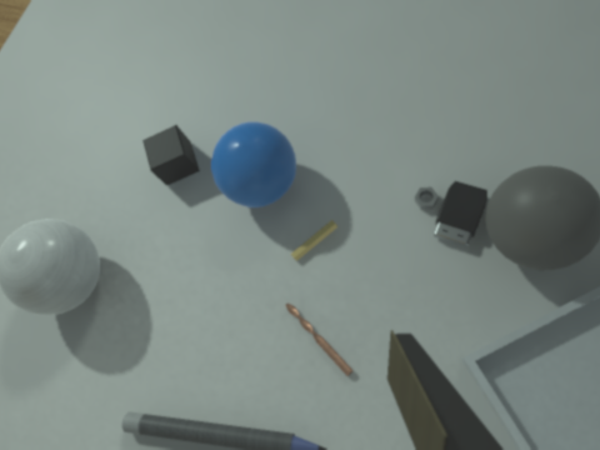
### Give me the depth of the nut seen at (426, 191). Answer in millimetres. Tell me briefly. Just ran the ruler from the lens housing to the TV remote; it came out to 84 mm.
338 mm, roughly.

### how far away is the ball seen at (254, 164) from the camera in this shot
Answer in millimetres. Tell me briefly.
Around 316 mm.

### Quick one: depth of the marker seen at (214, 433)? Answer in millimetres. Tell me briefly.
About 305 mm from the camera.

